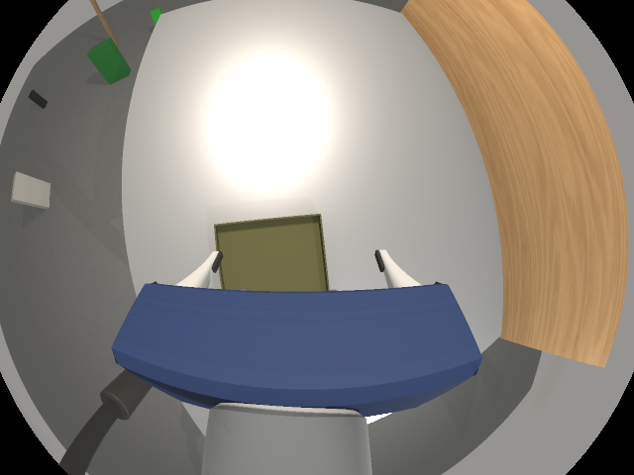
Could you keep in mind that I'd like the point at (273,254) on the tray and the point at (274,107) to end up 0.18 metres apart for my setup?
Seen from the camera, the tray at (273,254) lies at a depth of 0.335 metres.
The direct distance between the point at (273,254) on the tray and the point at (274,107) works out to 0.274 metres.
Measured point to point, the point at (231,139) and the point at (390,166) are 0.307 metres apart.
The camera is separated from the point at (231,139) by 0.329 metres.
